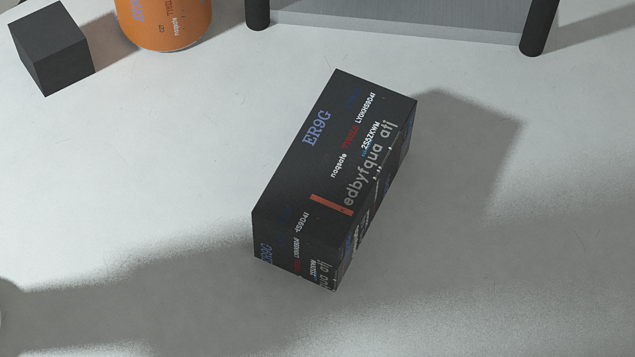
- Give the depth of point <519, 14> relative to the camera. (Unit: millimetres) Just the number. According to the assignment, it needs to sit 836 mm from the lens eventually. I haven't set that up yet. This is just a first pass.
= 819
